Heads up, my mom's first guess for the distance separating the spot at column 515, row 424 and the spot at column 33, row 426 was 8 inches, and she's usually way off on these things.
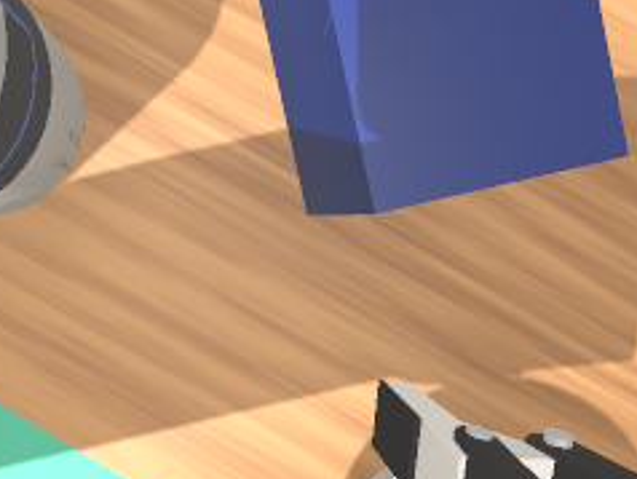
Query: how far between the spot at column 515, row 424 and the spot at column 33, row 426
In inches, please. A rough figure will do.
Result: 6 inches
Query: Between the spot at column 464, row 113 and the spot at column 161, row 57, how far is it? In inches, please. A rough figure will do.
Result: 4 inches
